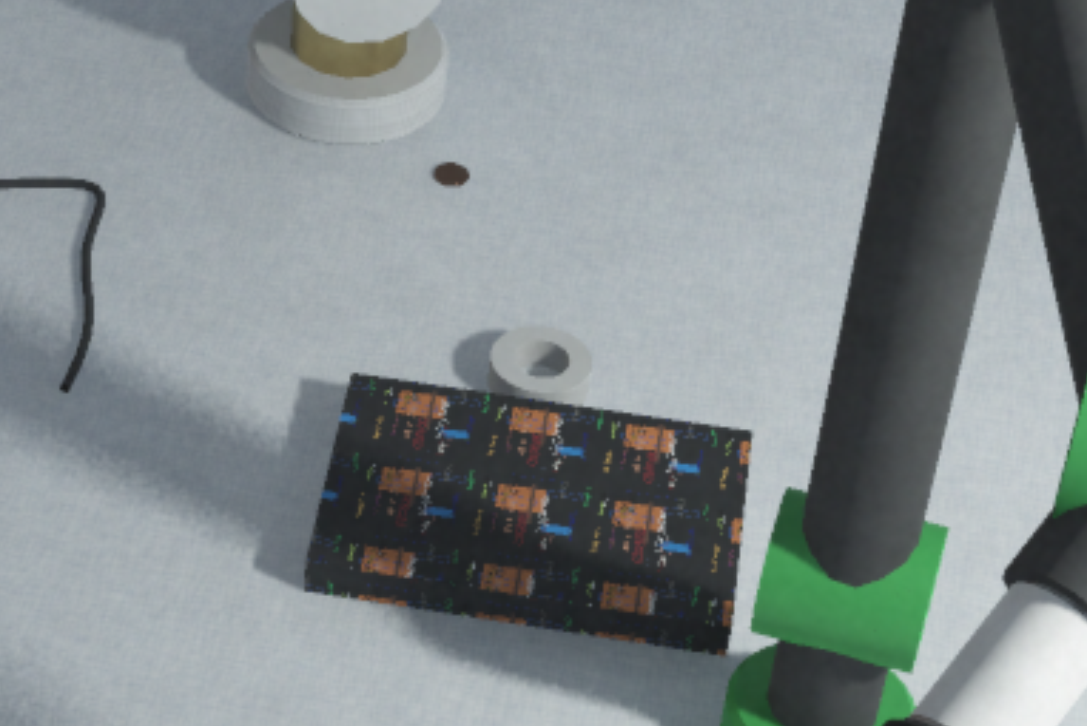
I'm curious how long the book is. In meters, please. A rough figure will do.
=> 0.2 meters
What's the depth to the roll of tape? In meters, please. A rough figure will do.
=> 1.9 meters
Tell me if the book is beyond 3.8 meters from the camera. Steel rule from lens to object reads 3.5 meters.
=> nope
